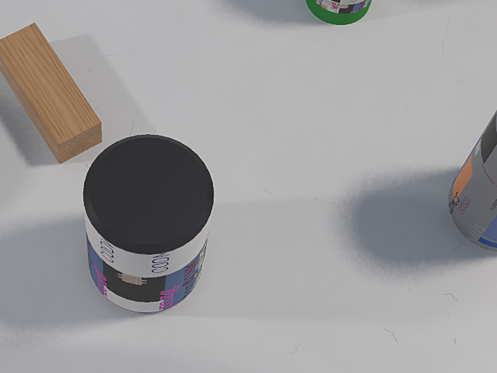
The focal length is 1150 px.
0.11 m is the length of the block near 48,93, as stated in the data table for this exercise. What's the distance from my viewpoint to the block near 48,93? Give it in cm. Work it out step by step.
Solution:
True span = 11.0 cm (given)
Opposite edges: (11, 34), (85, 150)
Apparent span = sqrt((85 - 11)^2 + (150 - 34)^2) = 138 px
Depth = focal length * true span / apparent span = 1150 * 11.0 / 138 = 91.7 cm
